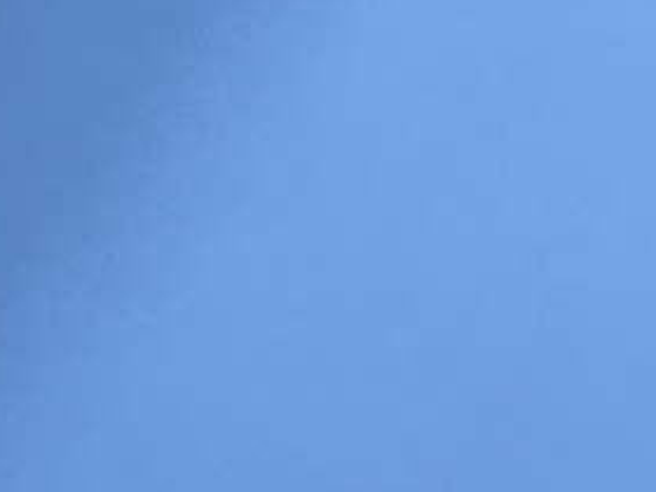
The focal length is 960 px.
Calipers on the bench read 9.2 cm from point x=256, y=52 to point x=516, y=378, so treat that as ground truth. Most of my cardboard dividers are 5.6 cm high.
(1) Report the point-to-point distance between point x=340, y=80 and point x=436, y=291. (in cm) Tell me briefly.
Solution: I get 5.1 cm.
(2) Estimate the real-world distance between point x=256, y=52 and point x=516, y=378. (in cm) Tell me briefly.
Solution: Based on your figure, 9.2 cm.
